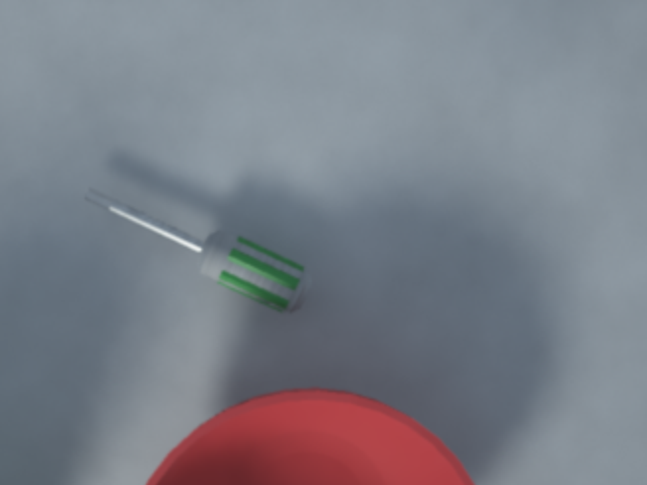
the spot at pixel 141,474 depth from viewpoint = 25.7 centimeters
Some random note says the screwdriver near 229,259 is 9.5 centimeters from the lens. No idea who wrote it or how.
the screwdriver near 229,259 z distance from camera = 23.5 centimeters
